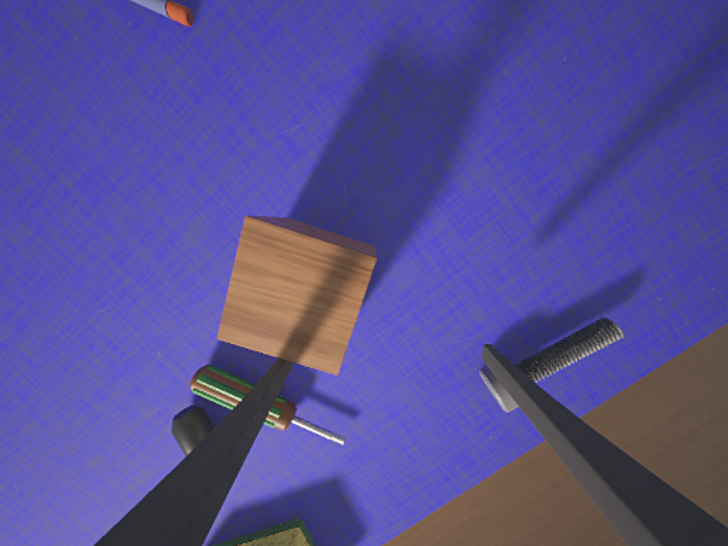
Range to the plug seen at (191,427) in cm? 19.3 cm
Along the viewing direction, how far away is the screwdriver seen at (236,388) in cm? 19.1 cm
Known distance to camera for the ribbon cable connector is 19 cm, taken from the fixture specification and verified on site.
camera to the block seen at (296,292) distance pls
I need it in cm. 12.8 cm
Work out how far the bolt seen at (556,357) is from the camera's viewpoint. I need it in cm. 17.7 cm
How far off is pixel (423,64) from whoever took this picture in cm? 16.5 cm
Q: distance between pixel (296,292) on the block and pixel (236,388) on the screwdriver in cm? 11.3 cm
